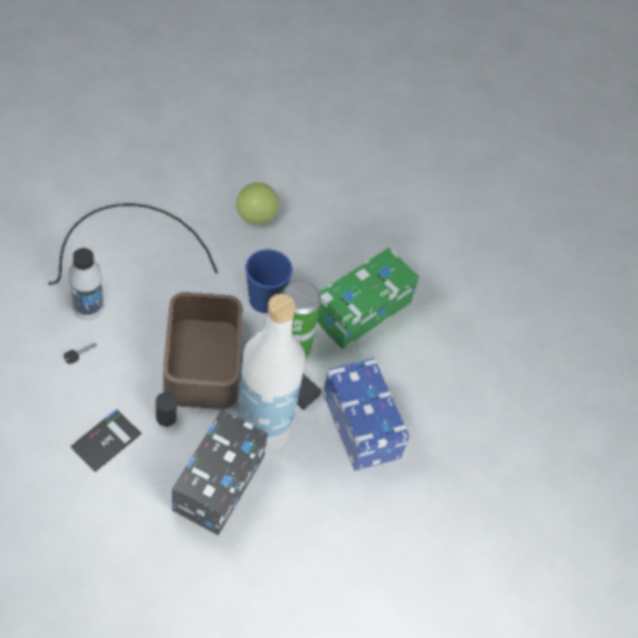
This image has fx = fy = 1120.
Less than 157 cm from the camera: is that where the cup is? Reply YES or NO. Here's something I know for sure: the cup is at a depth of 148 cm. YES.
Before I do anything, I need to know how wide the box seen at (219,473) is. Roughly 7 cm.
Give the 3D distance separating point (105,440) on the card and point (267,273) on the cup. Roughly 31 cm.
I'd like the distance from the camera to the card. Roughly 137 cm.
